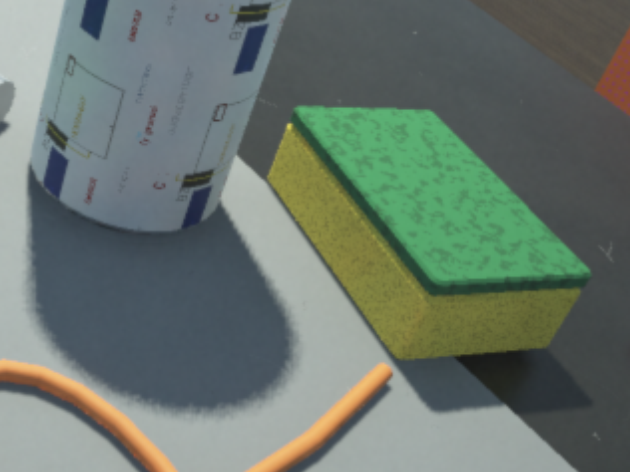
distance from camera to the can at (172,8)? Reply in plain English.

The camera is 0.28 m from the can at (172,8).

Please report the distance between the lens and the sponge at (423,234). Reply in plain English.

Roughly 0.325 m.

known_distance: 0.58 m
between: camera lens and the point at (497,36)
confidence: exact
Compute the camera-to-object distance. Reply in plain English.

I'll go with the given 0.58 m.

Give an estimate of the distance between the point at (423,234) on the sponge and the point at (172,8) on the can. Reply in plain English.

Straight line: 0.102 m.

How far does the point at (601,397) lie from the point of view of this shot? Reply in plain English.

It's 0.35 m away.

